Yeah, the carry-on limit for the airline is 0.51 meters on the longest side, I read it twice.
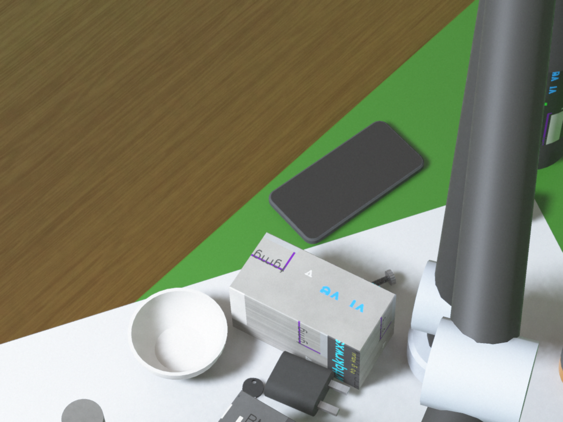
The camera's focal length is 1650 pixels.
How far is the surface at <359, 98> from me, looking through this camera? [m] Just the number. 2.44
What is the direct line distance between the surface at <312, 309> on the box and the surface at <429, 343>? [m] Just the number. 0.11
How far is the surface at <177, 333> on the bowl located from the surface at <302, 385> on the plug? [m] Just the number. 0.13
